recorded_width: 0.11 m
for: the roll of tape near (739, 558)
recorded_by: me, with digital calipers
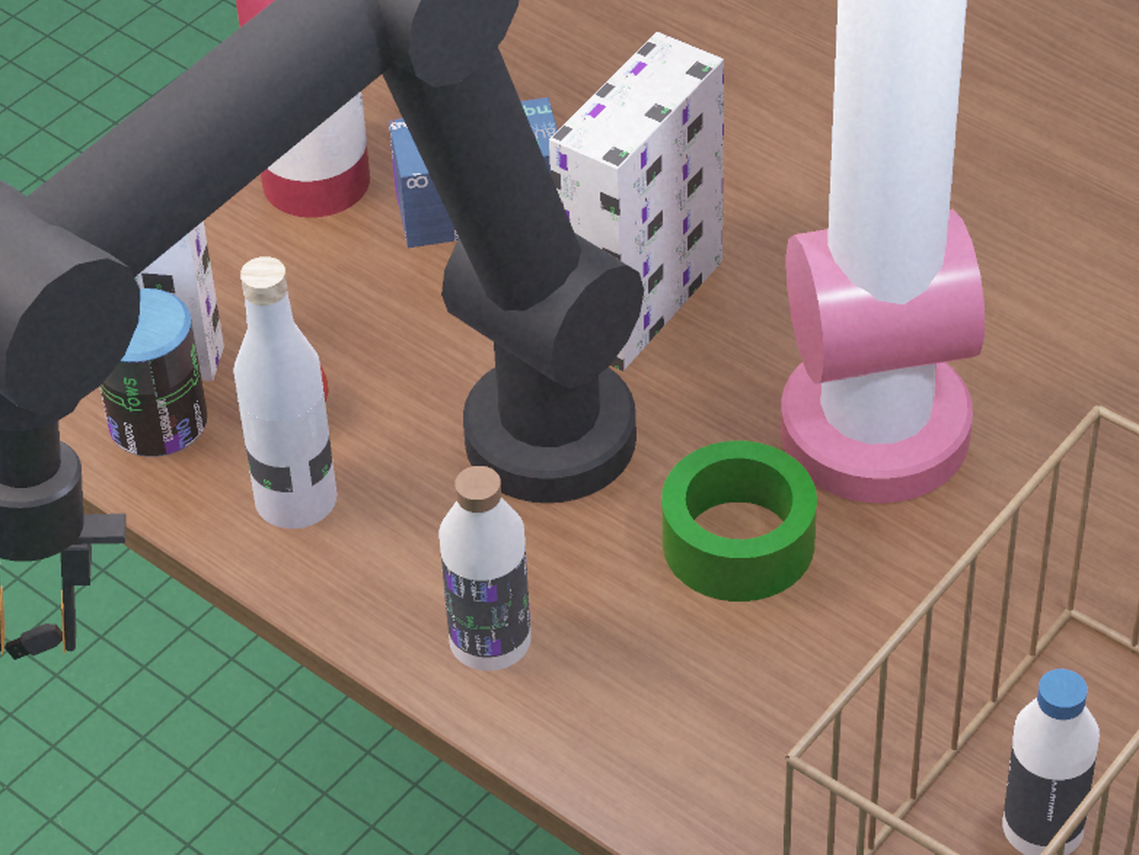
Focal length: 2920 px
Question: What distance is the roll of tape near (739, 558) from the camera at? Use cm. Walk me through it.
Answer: True size ≈ 11.0 cm (given)
Edge pixels: (661, 521), (814, 521)
Size in pixels = 814 − 661 = 153 px
Depth = focal length × true size ÷ size in pixels = 2920 × 11.0 ÷ 153 = 209.9 cm
